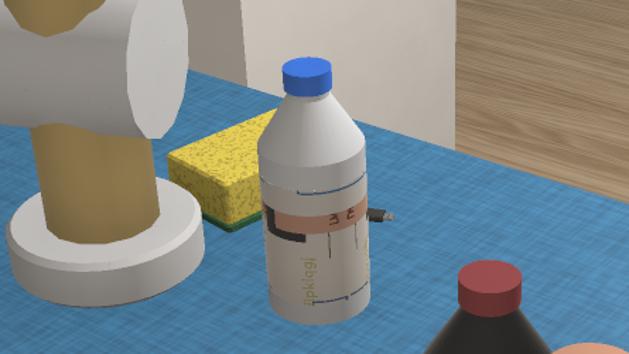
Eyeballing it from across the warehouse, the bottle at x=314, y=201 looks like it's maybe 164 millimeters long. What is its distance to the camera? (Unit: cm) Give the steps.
True size ≈ 17.1 cm
Opposite edges: (307, 57), (318, 324)
Size in the image = √((318 - 307)² + (324 - 57)²) = 267 px
Focal length ≈ 1450 px
Distance from the camera = focal length · true size / size in the image = 1450 · 17.1 / 267 = 92.9 cm
